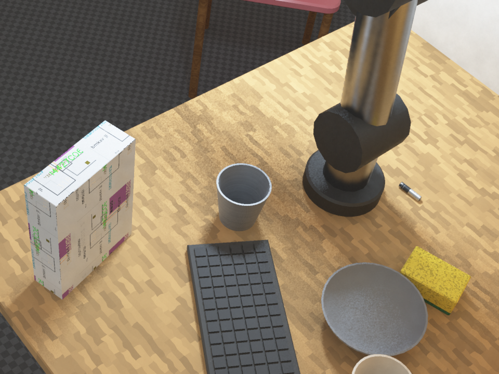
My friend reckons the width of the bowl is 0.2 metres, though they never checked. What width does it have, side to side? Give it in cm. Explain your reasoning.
Depth ≈ 119.0 cm
Edge pixels: (325, 285), (423, 334)
Size in the image = √((423 − 325)² + (334 − 285)²) = 110 px
Focal length ≈ 800 px
Real size = depth × size in the image / focal length = 119.0 × 110 / 800 = 16.4 cm
